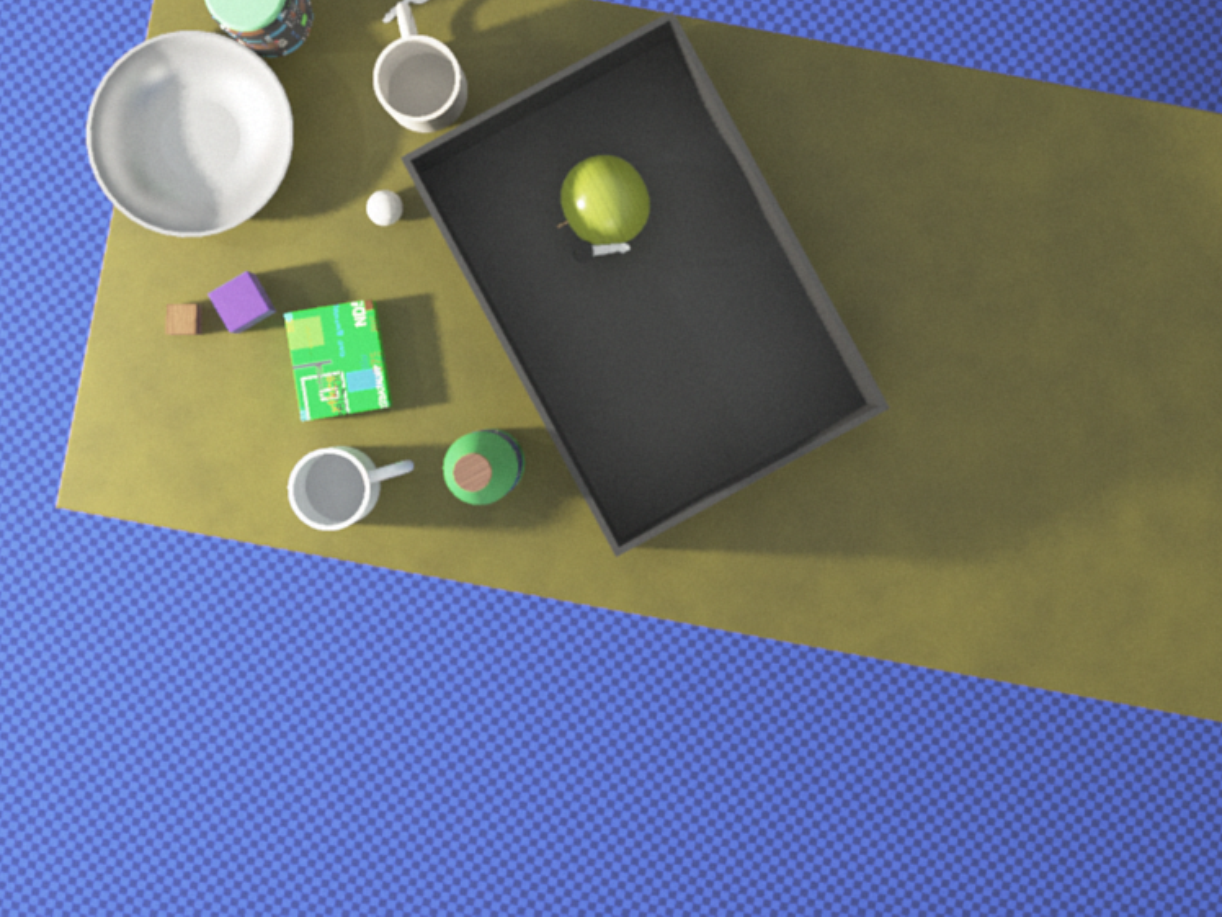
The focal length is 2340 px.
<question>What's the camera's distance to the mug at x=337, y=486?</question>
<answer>6.8ft.</answer>
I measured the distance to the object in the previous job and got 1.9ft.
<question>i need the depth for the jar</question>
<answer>6.3ft.</answer>
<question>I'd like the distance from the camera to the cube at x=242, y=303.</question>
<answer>6.7ft.</answer>
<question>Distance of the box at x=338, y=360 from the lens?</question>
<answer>6.7ft.</answer>
